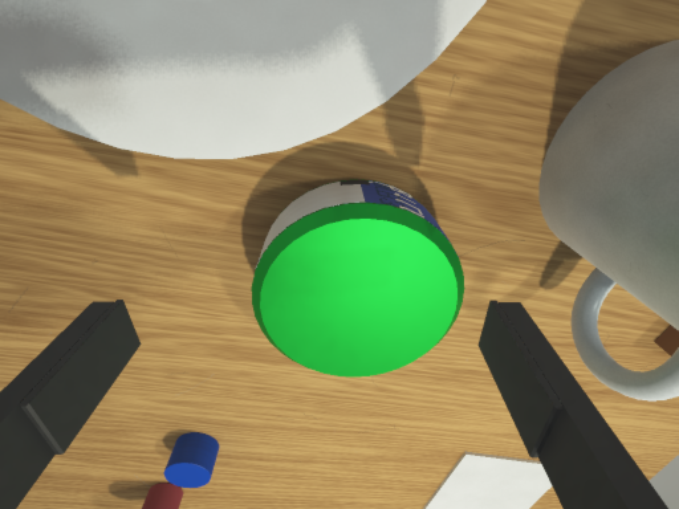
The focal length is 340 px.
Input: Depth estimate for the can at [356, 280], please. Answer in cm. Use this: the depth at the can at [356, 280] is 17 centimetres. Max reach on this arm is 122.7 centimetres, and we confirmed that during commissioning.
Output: 17
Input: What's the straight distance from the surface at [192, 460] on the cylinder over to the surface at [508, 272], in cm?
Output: 28.4
